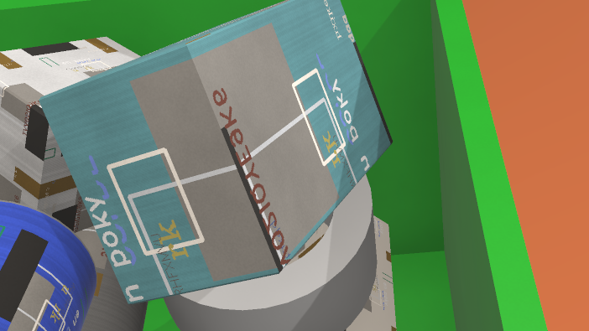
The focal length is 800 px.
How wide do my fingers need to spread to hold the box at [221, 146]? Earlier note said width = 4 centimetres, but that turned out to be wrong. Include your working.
Depth ≈ 26.1 cm
Edge pixels: (185, 39), (279, 272)
Size in pixels = √((279 − 185)² + (272 − 39)²) = 251 px
Real size = depth × size in pixels ÷ focal length = 26.1 × 251 ÷ 800 = 8.2 cm
